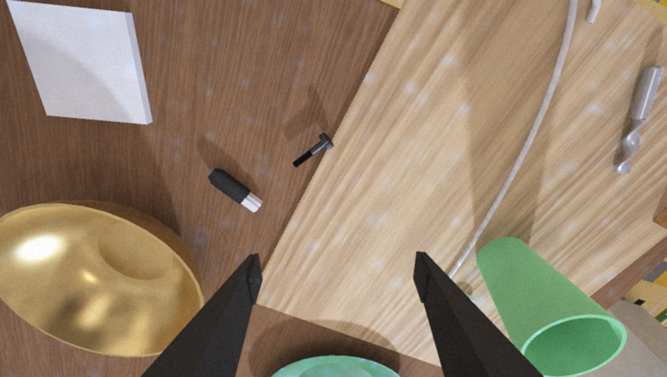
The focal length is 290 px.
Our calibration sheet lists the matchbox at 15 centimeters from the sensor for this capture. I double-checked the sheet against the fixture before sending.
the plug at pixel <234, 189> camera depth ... 26.1 centimeters
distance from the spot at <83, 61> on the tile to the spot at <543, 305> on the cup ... 38.6 centimeters
